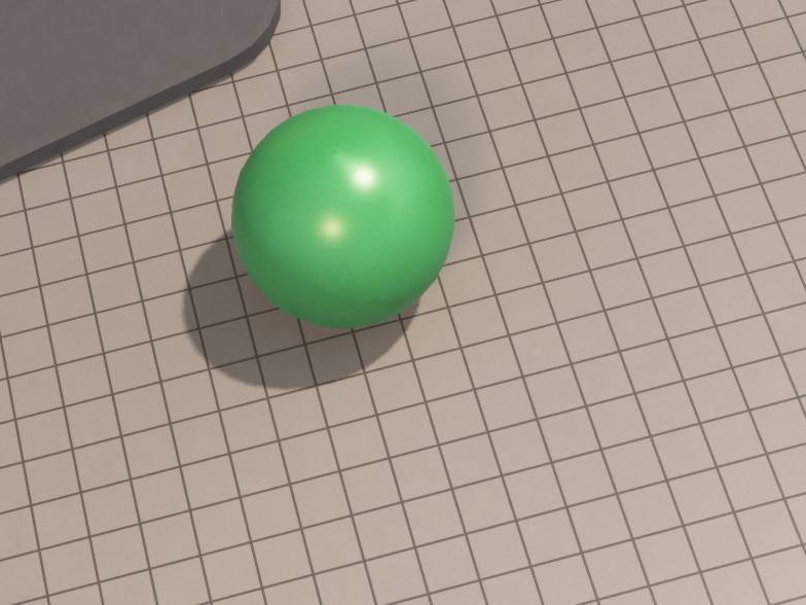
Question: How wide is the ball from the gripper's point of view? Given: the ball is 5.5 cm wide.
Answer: You said it's 5.5 cm.

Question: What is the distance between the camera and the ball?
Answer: It's 57.8 cm away.

